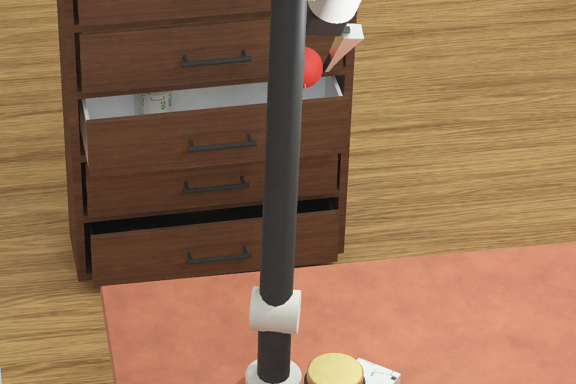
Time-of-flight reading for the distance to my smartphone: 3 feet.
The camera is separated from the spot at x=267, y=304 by 8.9 feet.
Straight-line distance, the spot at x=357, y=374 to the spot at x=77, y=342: 4.5 feet.
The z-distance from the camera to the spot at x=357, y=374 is 8.7 feet.
